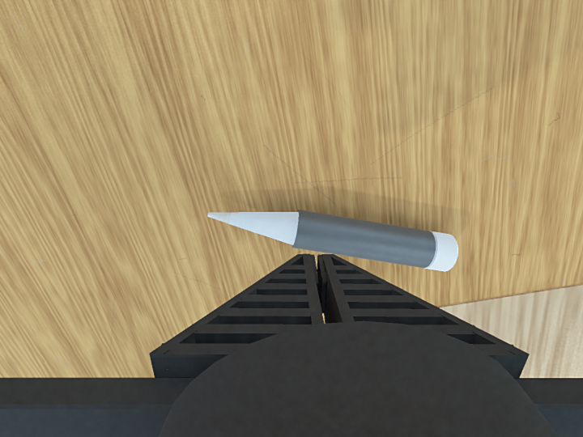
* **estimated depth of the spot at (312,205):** 15.5 cm
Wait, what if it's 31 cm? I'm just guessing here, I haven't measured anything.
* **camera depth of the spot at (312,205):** 15.5 cm
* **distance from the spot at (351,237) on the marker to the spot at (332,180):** 2.9 cm
